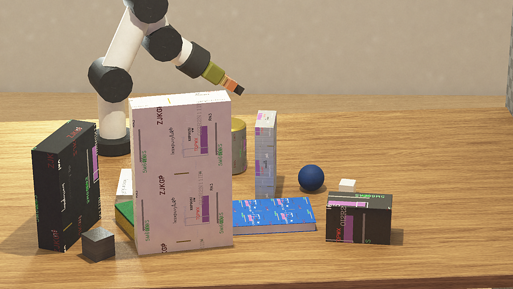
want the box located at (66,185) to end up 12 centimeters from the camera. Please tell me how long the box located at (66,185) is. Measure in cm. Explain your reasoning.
Distance ≈ 264.8 cm
Endpoints: (62, 125), (69, 247)
Apparent span = sqrt((69 - 62)^2 + (247 - 125)^2) = 122 px
Focal length ≈ 1350 px
Real span = distance * apparent span / focal length = 264.8 * 122 / 1350 = 23.9 cm
